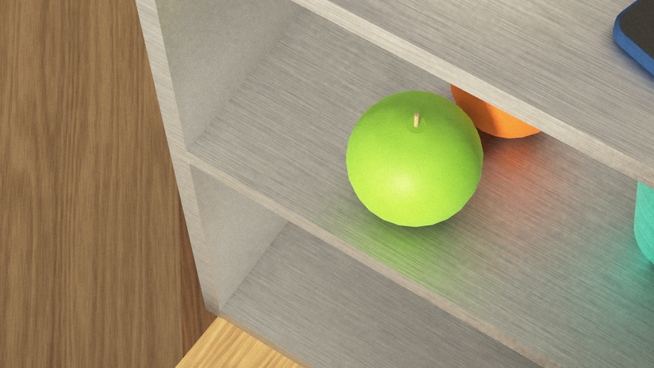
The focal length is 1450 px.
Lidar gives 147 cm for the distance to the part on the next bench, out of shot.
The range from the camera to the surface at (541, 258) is 80 cm.
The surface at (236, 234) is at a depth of 98 cm.
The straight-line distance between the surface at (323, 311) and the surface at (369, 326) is 3 cm.
